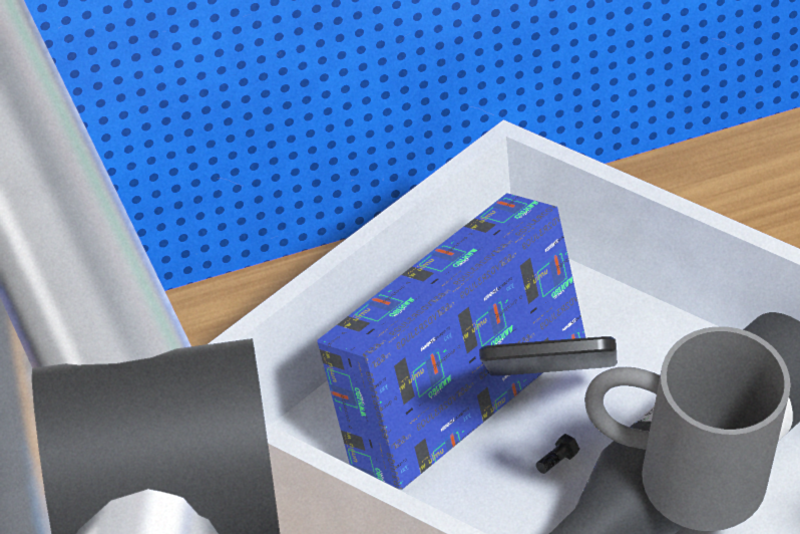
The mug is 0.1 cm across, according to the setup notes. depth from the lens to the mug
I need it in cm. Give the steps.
0.1 cm can't be right, so I'll go by the picture.
Actual size: about 9.8 cm
Edge pixels: (643, 469), (784, 363)
Size in the image = sqrt((784 - 643)^2 + (469 - 363)^2) = 176 px
Focal length: about 3880 px
Distance = focal length * actual size / size in the image = 3880 * 9.8 / 176 = 216.0 cm
